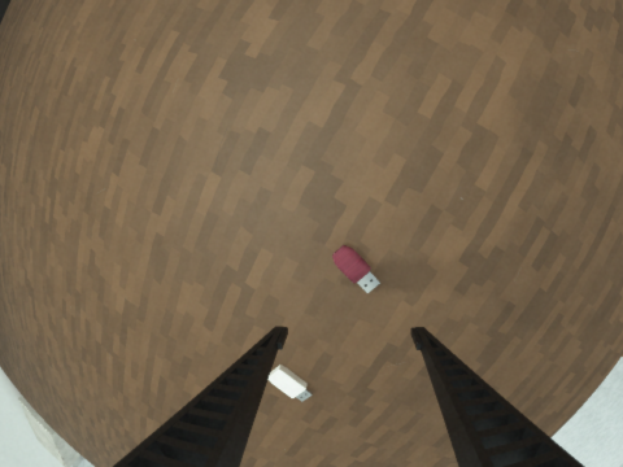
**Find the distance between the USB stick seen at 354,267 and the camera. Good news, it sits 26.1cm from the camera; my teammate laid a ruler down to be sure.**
26.1cm.

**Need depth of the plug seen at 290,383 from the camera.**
30.6cm.

